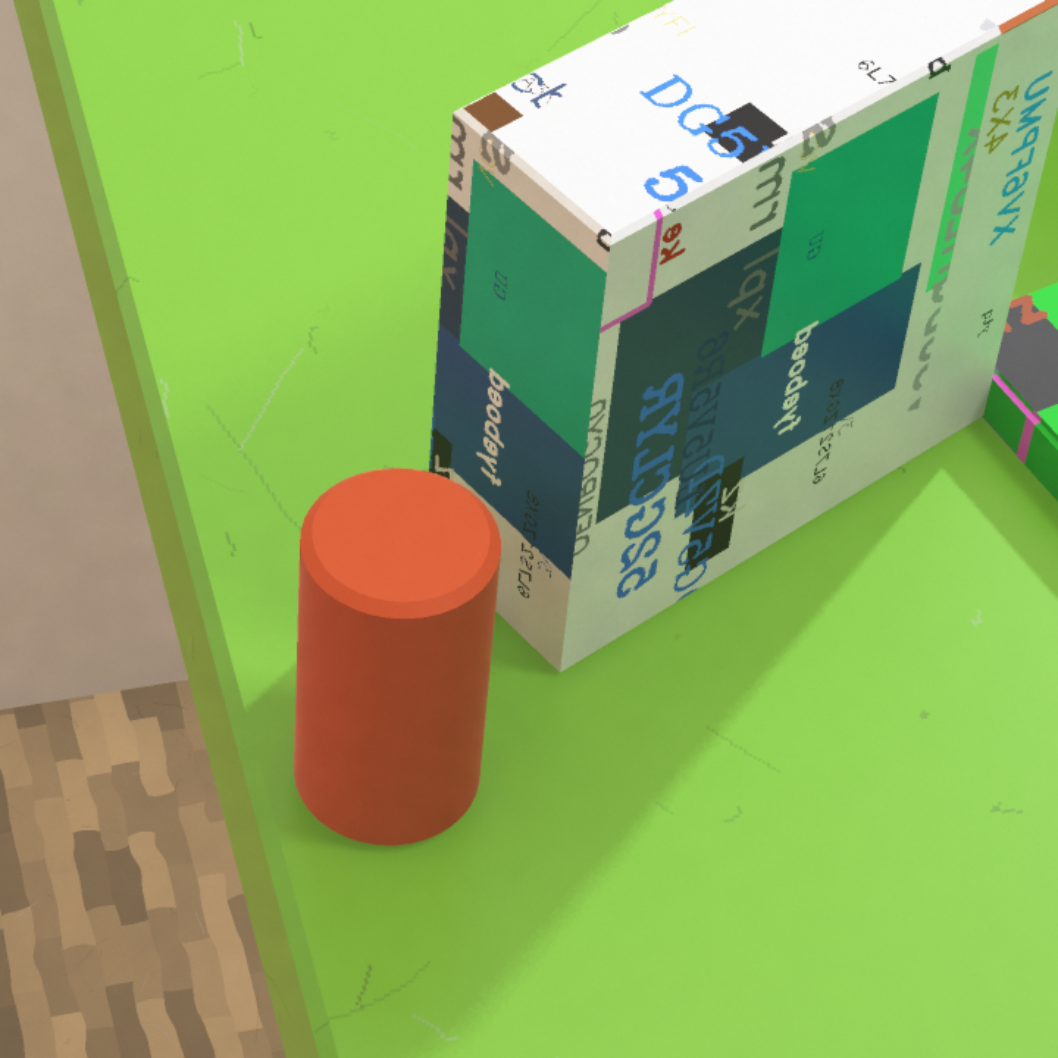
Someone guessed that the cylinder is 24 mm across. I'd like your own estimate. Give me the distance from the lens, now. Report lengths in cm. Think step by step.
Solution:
Actual span ≈ 2.4 cm
Edge pixels: (297, 653), (490, 660)
Span in the image = √((490 − 297)² + (660 − 653)²) = 193 px
Focal length ≈ 3410 px
Depth = focal length × actual span / span in the image = 3410 × 2.4 / 193 = 42.4 cm
